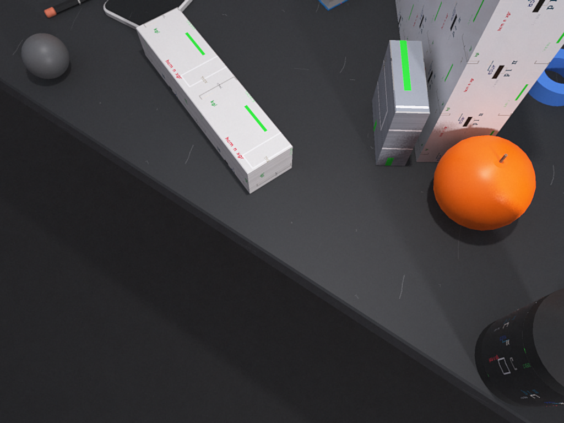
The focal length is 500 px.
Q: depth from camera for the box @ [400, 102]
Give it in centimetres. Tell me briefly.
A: Looks like 39 centimetres.
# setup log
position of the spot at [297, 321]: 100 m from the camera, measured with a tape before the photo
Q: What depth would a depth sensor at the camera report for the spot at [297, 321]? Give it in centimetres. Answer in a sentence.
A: Roughly 103.9 centimetres. The 100 m figure must have the wrong number or unit.
